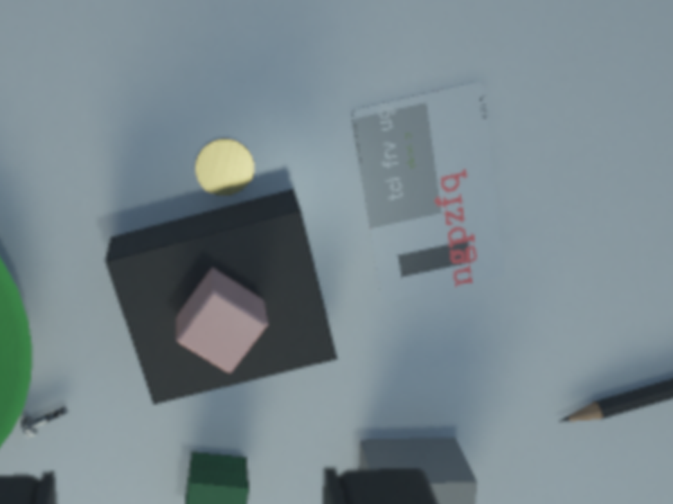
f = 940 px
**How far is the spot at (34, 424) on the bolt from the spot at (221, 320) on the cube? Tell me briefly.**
It's about 12.1 centimeters.

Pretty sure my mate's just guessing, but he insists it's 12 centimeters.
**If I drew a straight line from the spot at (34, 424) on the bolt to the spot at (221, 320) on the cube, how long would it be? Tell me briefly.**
I'd say 12.1 centimeters.

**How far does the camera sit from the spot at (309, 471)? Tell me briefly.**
About 44.5 centimeters.

